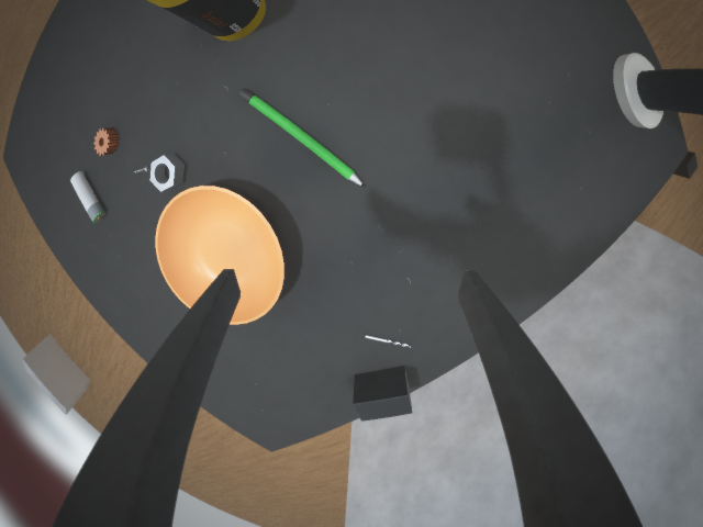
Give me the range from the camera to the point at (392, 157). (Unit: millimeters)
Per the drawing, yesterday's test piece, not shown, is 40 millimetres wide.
227
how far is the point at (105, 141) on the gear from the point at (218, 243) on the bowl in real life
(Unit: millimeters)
186
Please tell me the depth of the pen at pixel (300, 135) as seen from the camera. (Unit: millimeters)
215
